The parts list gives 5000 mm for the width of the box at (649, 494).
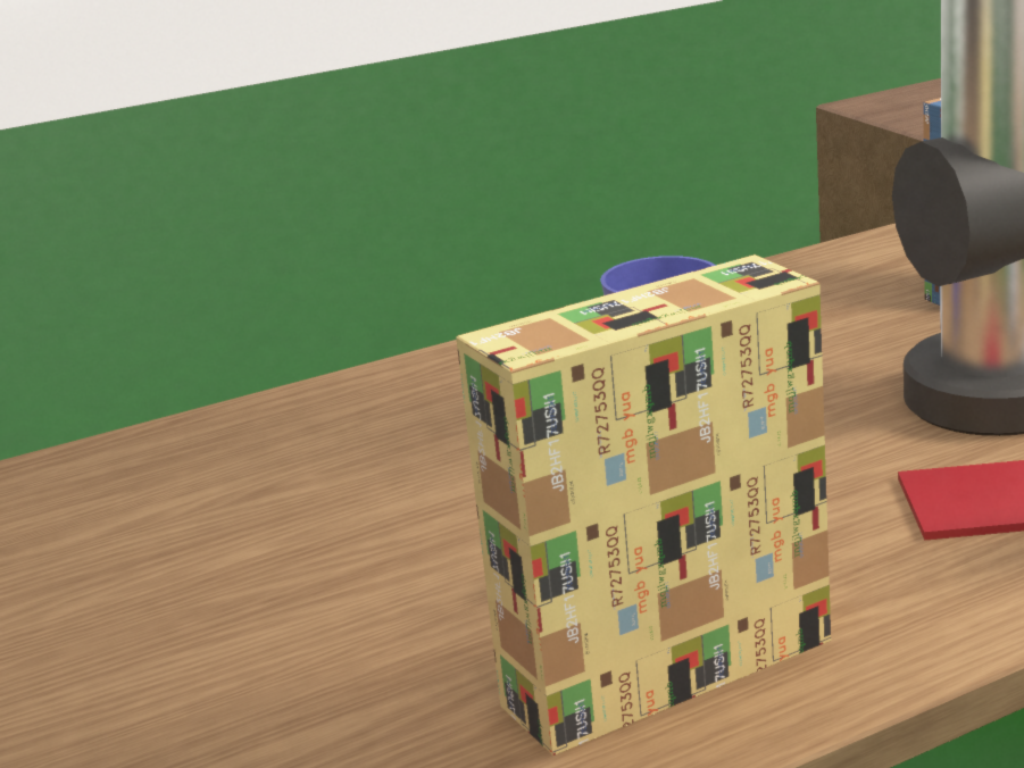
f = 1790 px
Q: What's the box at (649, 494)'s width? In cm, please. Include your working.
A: 5000 mm can't be right, so I'll go by the picture.
Depth: about 95.5 cm
Edge pixels: (478, 526), (825, 484)
Apparent size = sqrt((825 - 478)^2 + (526 - 484)^2) = 350 px
Actual size = depth * apparent size / focal length = 95.5 * 350 / 1790 = 18.7 cm
